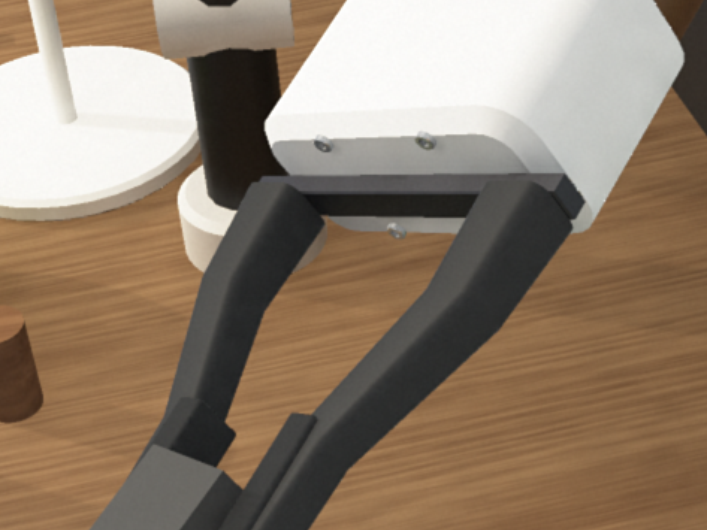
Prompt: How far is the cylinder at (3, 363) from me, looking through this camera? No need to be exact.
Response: 76 centimetres

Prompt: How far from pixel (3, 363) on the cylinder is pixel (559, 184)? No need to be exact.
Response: 43 centimetres

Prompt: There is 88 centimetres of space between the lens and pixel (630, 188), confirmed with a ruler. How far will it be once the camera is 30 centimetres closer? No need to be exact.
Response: 58 centimetres

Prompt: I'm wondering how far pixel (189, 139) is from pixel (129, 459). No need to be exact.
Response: 22 centimetres

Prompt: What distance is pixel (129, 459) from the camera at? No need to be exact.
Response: 75 centimetres

